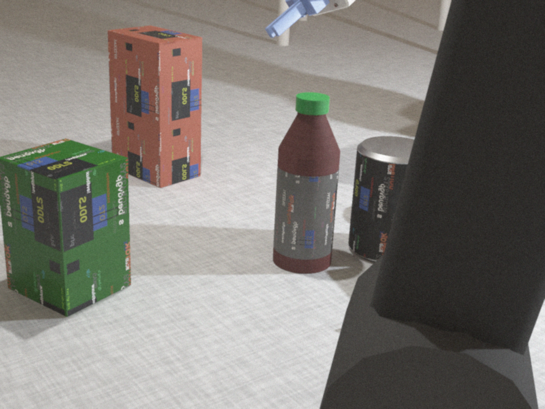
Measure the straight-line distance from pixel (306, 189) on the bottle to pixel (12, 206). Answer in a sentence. The Euclidean distance from pixel (306, 189) on the bottle to pixel (12, 206) measures 25.1 centimetres.
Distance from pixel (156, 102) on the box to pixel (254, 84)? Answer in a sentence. Measured in 3D, the distance from pixel (156, 102) on the box to pixel (254, 84) is 55 centimetres.
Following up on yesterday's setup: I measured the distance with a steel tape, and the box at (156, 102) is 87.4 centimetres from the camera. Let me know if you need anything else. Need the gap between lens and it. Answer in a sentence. Measured from the camera, the box at (156, 102) is 87.4 centimetres away.
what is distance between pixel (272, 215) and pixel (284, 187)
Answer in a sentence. In the real scene, pixel (272, 215) and pixel (284, 187) are separated by 15.2 centimetres, point to point.
